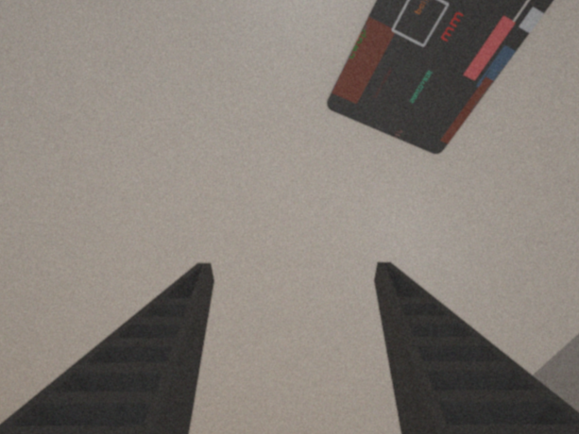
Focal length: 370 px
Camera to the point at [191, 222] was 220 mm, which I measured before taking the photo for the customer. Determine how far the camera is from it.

220 mm

